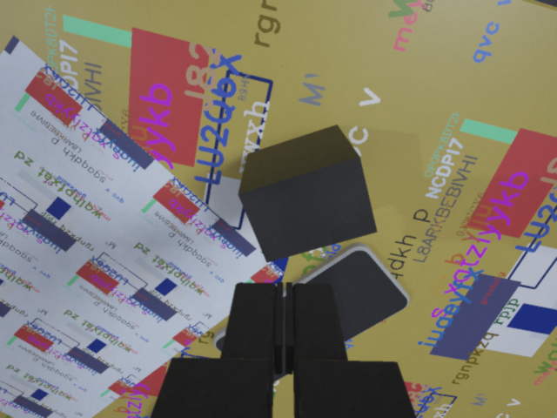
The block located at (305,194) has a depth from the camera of 0.155 m.
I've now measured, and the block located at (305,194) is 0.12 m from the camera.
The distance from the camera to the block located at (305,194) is 0.12 m.
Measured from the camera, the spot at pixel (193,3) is 0.134 m away.
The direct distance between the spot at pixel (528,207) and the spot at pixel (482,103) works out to 0.064 m.
